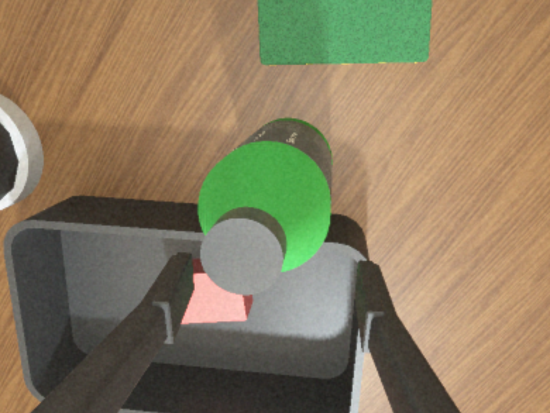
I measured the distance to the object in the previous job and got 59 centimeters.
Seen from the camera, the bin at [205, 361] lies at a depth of 37 centimeters.
